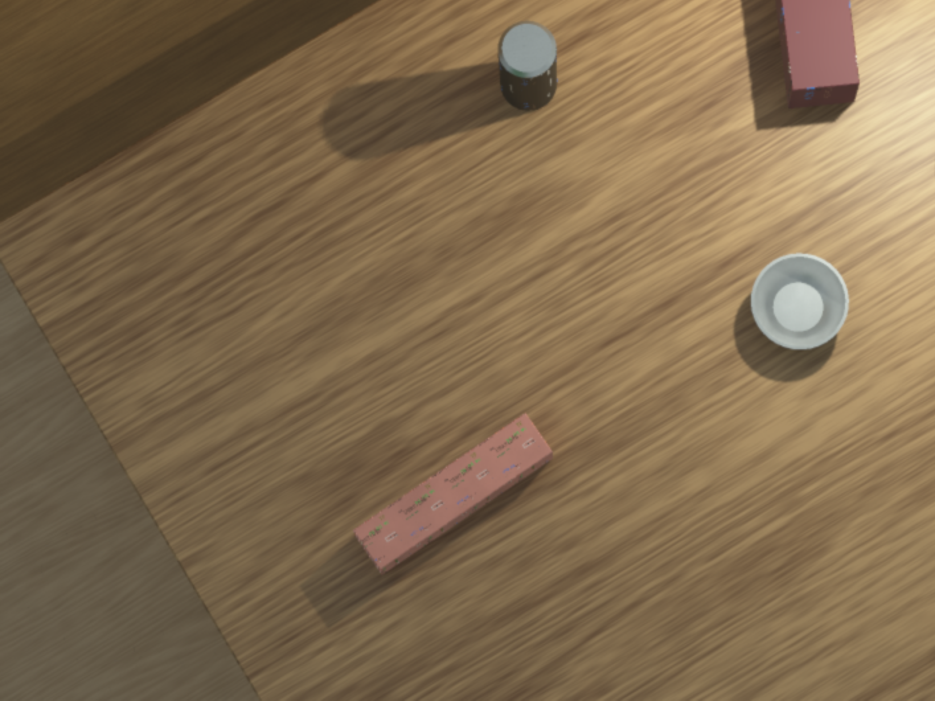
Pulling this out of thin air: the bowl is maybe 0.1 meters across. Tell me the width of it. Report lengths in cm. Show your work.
Depth ≈ 364.1 cm
Opposite edges: (751, 301), (848, 301)
Span in pixels = 848 - 751 = 97 px
Focal length ≈ 3970 px
True span = depth × span in pixels / focal length = 364.1 × 97 / 3970 = 8.9 cm
